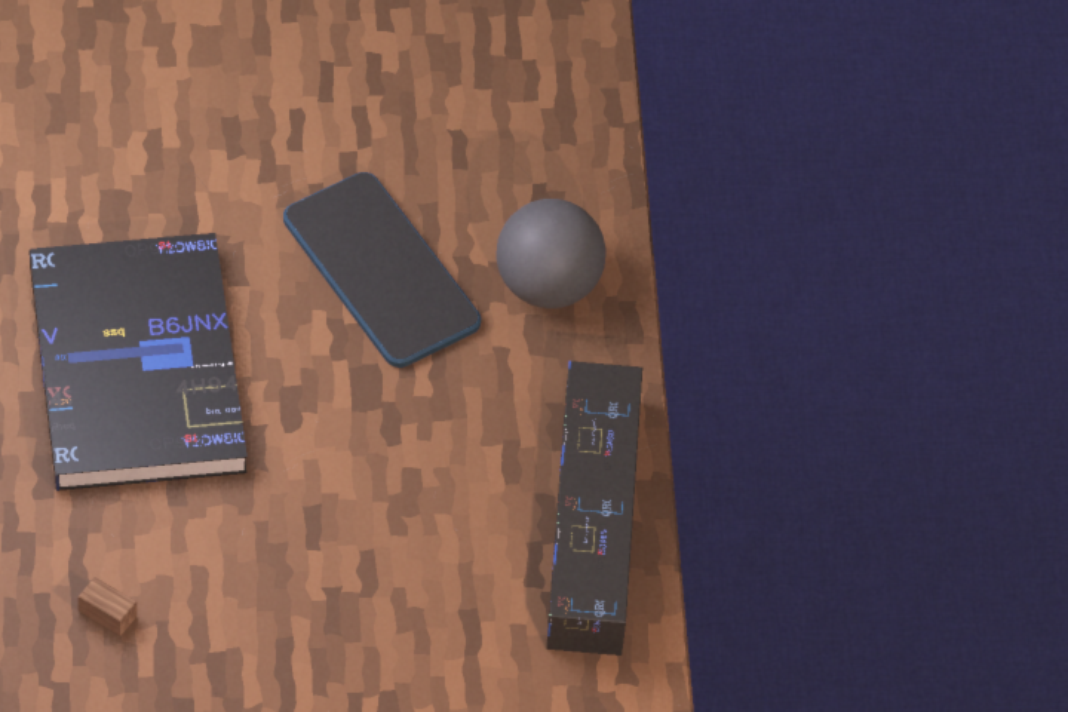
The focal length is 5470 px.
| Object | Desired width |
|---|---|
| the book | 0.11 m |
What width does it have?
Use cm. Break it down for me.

Depth ≈ 344.5 cm
Endpoints: (42, 372), (230, 350)
Span in pixels = √((230 - 42)² + (372 - 350)²) = 189 px
Real span = depth · span in pixels / focal length = 344.5 · 189 / 5470 = 11.9 cm
